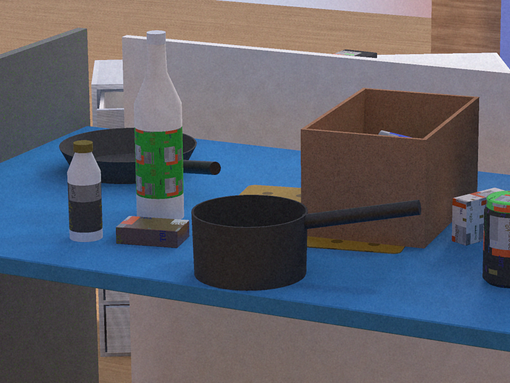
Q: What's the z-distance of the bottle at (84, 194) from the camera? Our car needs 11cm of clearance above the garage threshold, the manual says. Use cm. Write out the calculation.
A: True size ≈ 5.0 cm
Edge pixels: (68, 191), (101, 190)
Apparent size = √((101 - 68)² + (191 - 190)²) = 33 px
Focal length ≈ 2010 px
Depth = focal length × true size / apparent size = 2010 × 5.0 / 33 = 304.5 cm
